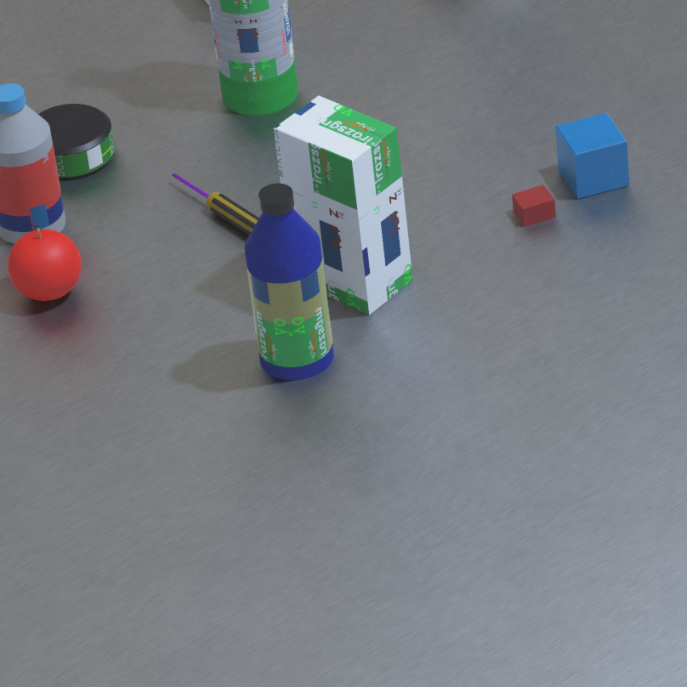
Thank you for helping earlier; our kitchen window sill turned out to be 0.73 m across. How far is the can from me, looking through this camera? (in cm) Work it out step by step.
Real size: about 5.9 cm
Endpoints: (54, 146), (111, 127)
Size in the image = sqrt((111 - 54)^2 + (146 - 127)^2) = 60 px
Focal length: about 3750 px
Distance = focal length * real size / size in the image = 3750 * 5.9 / 60 = 368.8 cm
